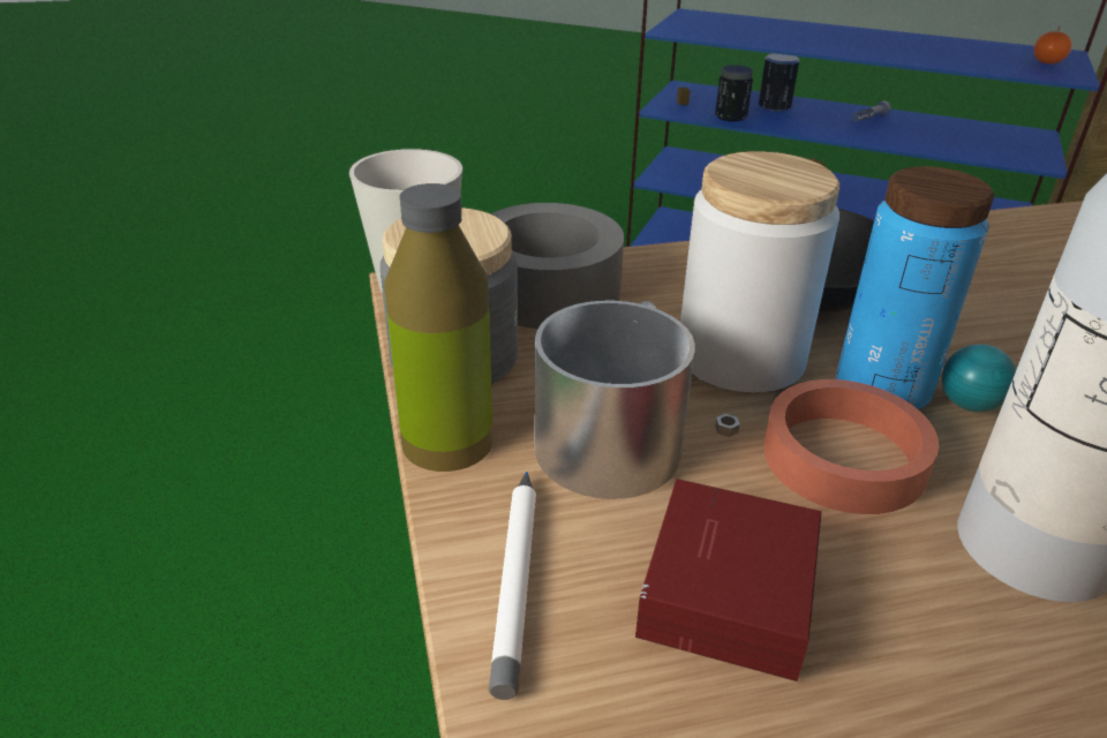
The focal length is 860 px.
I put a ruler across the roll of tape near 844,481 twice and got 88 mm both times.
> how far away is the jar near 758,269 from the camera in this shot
The camera is 499 mm from the jar near 758,269.
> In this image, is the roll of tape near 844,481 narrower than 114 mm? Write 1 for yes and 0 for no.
1
